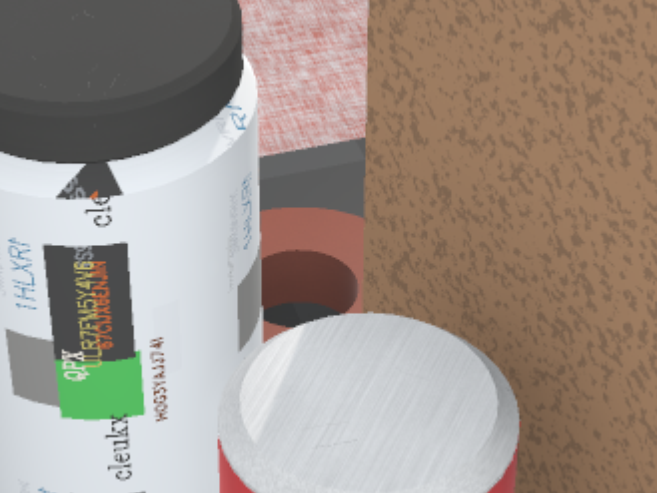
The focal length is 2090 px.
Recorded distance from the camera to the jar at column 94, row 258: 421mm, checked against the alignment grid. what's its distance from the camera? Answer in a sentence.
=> The camera is separated from the jar at column 94, row 258 by 421mm.
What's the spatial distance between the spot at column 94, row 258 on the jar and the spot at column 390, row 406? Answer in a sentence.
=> The direct distance between the spot at column 94, row 258 on the jar and the spot at column 390, row 406 works out to 86mm.
